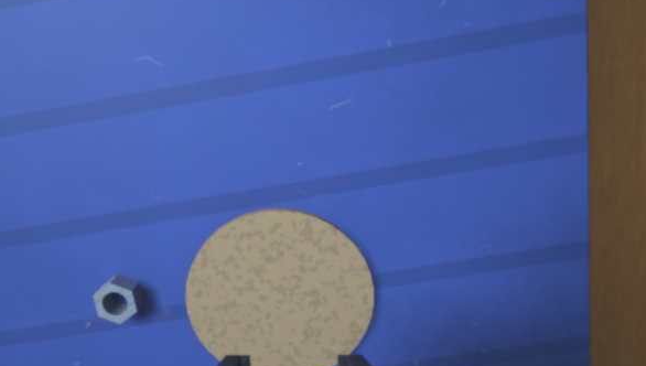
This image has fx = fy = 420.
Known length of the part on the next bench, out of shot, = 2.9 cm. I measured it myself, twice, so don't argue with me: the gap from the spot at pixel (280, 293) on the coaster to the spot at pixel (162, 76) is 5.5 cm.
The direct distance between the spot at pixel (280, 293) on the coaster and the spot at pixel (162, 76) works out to 5.5 cm.
